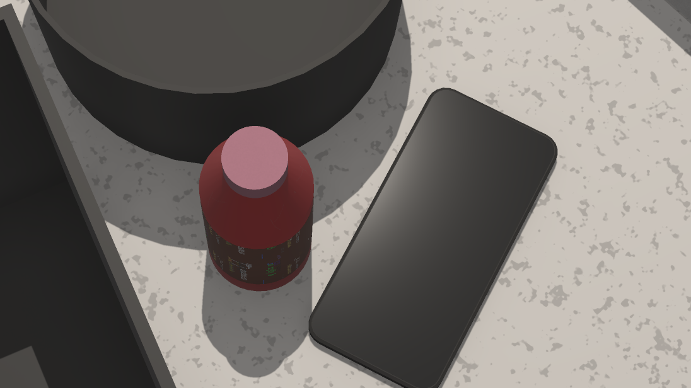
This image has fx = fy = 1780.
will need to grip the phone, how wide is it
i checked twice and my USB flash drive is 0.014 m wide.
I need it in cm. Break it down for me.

Distance from the camera ≈ 92.1 cm
Edge pixels: (369, 206), (497, 272)
Apparent span = sqrt((497 - 369)^2 + (272 - 206)^2) = 144 px
Real span = distance from the camera * apparent span / focal length = 92.1 * 144 / 1780 = 7.5 cm
